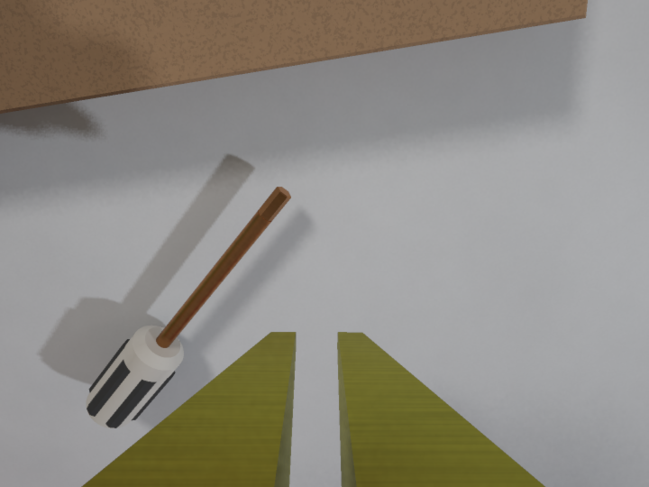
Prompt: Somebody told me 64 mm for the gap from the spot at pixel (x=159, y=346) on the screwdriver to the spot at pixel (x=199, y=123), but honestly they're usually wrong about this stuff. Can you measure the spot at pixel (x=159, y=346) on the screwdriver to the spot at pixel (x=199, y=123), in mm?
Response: 78 mm

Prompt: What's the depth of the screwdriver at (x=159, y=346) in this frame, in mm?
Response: 151 mm

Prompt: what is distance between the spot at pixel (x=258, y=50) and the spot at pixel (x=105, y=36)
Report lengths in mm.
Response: 35 mm

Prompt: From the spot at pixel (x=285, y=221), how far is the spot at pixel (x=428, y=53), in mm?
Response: 66 mm

